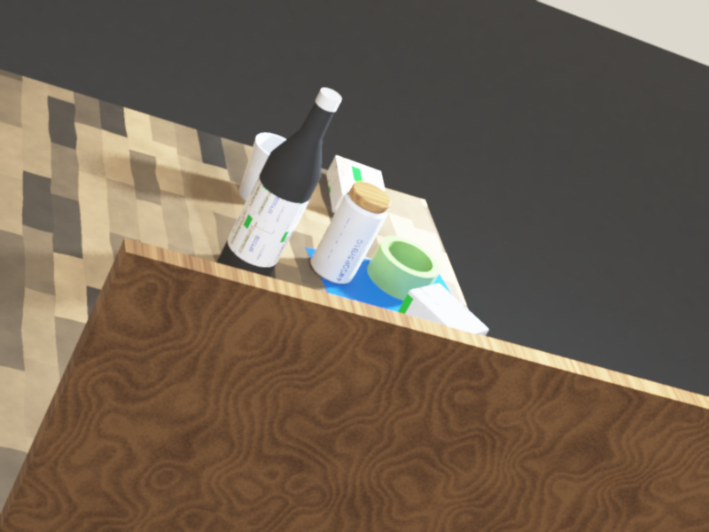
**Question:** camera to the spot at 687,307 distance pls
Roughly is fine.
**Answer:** ~5 m

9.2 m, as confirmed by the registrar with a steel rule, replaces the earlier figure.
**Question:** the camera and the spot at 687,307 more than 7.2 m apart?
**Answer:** yes

